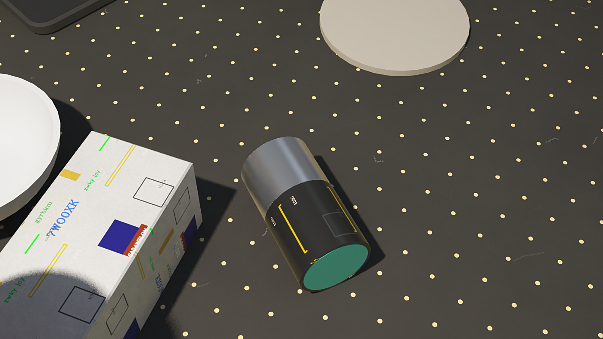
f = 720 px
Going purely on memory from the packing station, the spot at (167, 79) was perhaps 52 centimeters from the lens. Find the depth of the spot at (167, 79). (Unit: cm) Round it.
38 centimeters
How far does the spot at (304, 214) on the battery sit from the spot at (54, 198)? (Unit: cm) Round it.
10 centimeters
